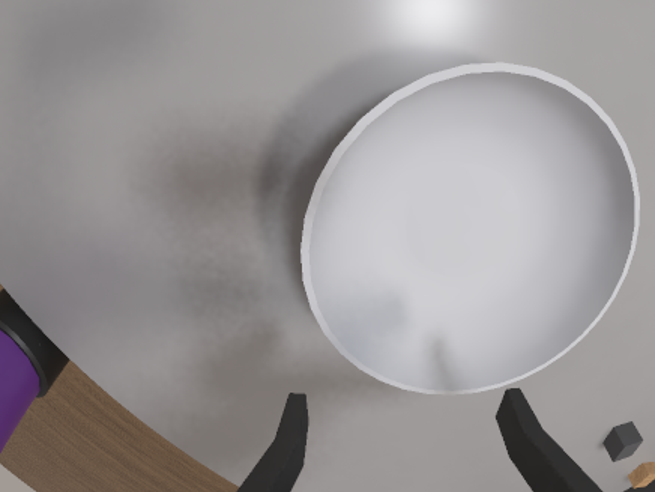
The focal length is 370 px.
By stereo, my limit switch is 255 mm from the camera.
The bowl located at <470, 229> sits 169 mm from the camera.
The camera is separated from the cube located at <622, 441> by 234 mm.
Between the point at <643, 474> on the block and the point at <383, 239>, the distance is 504 mm.
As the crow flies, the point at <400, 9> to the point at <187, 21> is 92 mm.
